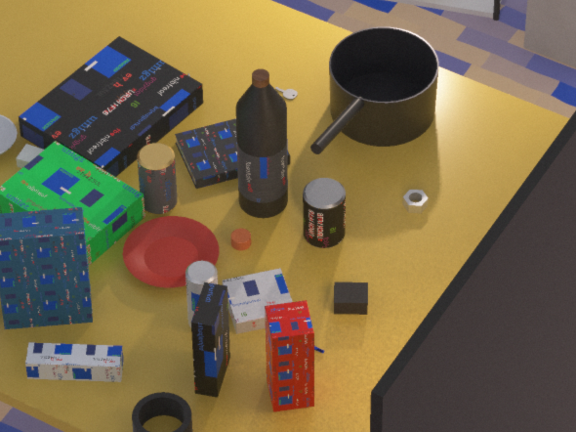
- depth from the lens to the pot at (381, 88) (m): 4.7
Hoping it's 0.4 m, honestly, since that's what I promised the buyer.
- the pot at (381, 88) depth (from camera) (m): 4.7
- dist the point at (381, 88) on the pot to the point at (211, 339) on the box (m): 0.8
